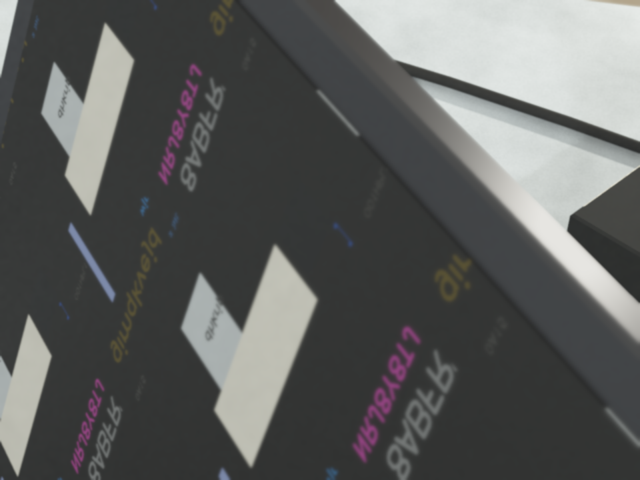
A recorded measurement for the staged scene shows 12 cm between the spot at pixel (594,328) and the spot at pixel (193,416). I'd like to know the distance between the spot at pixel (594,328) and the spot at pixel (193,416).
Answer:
12 cm
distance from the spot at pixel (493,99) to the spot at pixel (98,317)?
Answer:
38.4 cm
